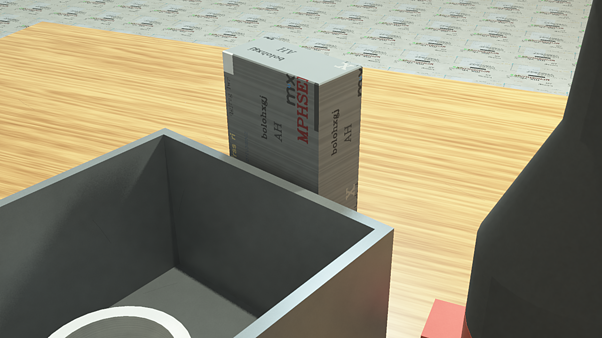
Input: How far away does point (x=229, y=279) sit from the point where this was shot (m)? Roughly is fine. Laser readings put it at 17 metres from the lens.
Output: I think there's been a mix-up: it looks like 0.5 metres, not 17 metres.
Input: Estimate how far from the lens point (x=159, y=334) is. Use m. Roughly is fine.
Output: Close to 0.41 metres.
